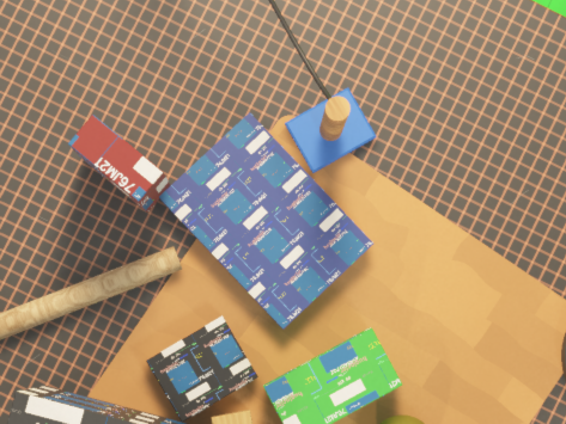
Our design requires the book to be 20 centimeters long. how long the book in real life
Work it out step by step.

Depth ≈ 233.6 cm
Edge pixels: (204, 155), (327, 285)
Apparent size = √((327 − 204)² + (285 − 155)²) = 179 px
Focal length ≈ 2320 px
Physical size = depth × apparent size / focal length = 233.6 × 179 / 2320 = 18.0 cm
